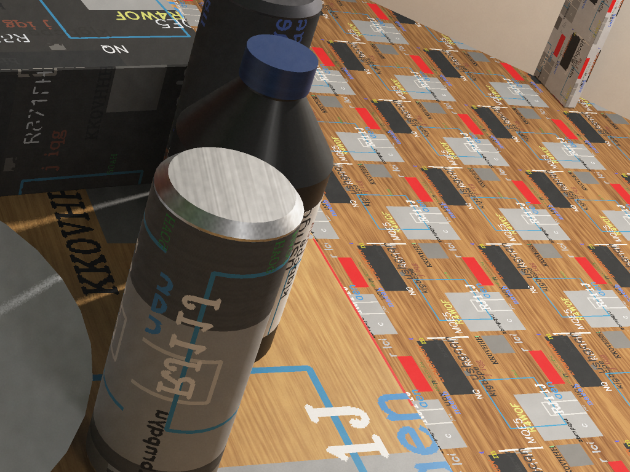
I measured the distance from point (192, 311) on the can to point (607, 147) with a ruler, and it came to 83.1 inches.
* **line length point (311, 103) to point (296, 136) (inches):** 69.8
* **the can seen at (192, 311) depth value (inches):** 14
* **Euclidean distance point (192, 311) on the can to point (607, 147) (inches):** 83.1
